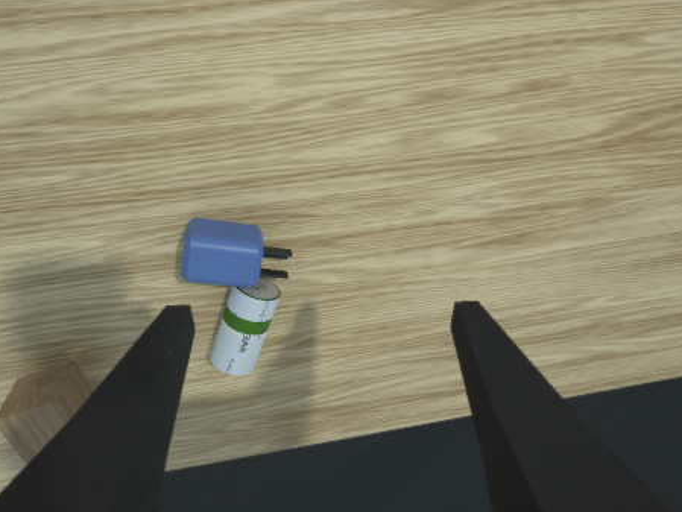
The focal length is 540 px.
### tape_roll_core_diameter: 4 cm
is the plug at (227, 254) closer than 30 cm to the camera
yes

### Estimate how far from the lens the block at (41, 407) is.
27.4 cm

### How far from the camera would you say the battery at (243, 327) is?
28.4 cm

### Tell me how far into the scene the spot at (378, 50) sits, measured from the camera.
26 cm

